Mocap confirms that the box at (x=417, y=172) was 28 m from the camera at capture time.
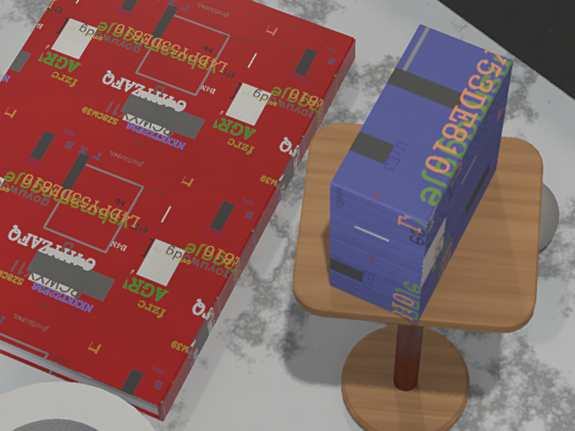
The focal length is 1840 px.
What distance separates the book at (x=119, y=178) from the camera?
Around 38.7 in.
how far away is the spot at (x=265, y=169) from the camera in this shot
That's 38.8 in.
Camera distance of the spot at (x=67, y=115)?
I'd say 39.5 in.
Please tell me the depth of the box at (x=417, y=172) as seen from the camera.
About 27.7 in, going by the photo. Is 28 m a typo?
